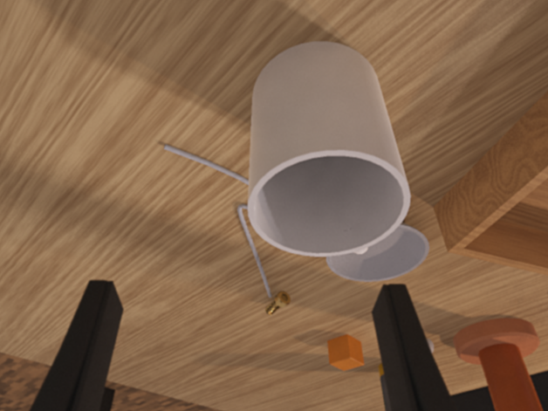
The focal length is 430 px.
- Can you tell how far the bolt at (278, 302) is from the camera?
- 43 cm or so.
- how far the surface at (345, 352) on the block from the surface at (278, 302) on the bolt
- Approximately 13 cm.
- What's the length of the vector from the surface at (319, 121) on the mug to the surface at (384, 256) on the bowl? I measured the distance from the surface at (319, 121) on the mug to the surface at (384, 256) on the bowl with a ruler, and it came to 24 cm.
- The answer is 24 cm.
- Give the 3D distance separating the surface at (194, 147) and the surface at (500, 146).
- 22 cm
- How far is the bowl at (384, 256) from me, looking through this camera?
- The camera is 41 cm from the bowl at (384, 256).
